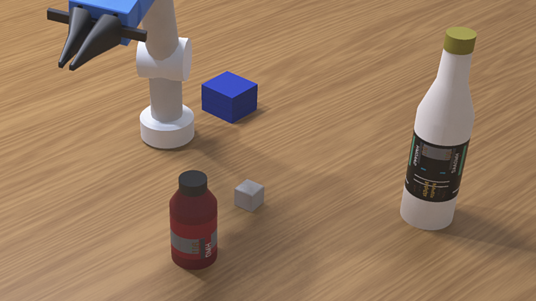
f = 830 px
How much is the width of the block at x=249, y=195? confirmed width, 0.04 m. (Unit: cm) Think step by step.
Actual span ≈ 4.0 cm (your figure)
So the width is 4.0 cm.
